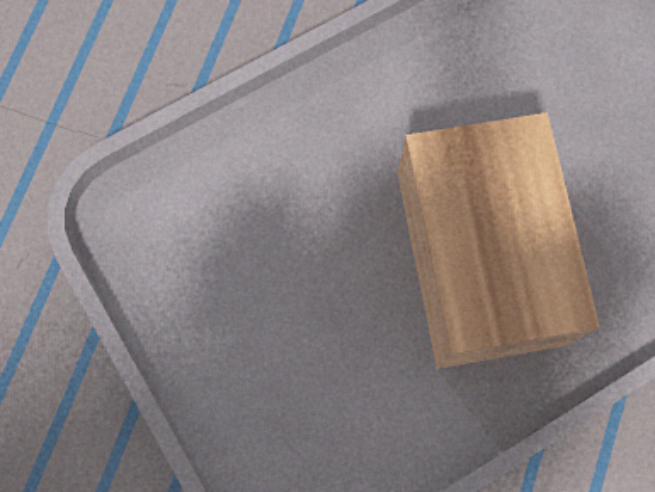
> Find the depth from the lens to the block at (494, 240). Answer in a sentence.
It's roughly 24 centimeters from the lens.
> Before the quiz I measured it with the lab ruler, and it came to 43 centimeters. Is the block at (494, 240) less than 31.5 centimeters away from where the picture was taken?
no
